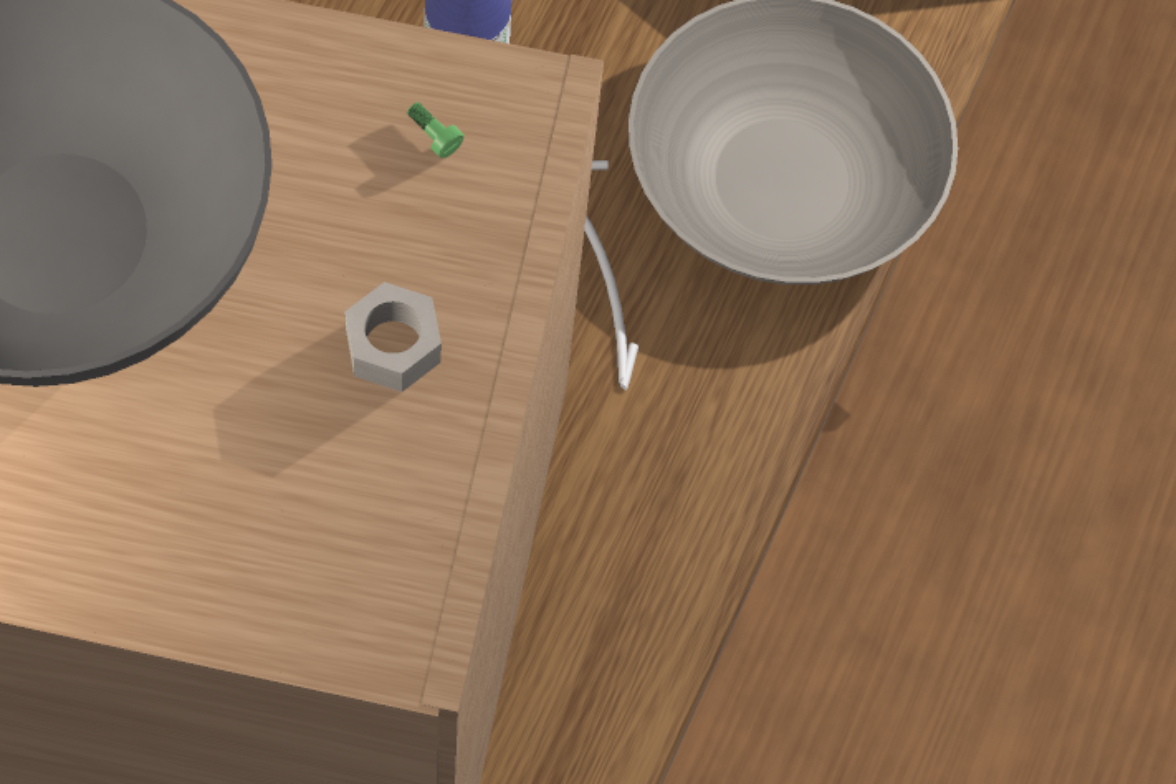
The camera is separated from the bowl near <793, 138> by 1.73 m.
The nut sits 1.25 m from the camera.
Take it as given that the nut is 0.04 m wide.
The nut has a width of 0.04 m.
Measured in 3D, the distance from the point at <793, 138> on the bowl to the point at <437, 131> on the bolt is 0.5 m.
